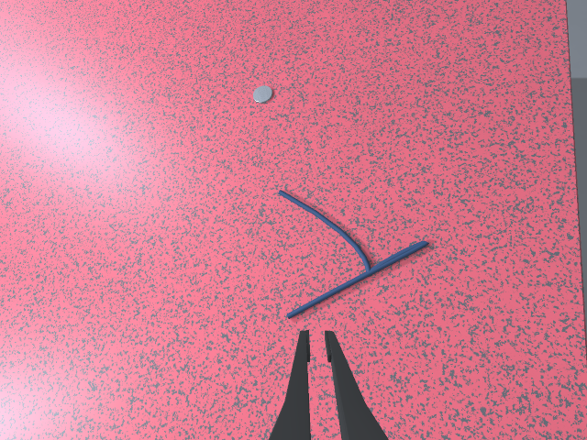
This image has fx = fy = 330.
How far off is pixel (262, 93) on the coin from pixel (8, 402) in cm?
37.1
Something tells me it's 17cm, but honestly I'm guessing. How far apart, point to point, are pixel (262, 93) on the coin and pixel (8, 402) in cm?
37.1
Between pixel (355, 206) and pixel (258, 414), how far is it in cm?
18.1
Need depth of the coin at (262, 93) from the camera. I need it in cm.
34.6
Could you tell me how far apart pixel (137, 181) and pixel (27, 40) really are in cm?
32.4
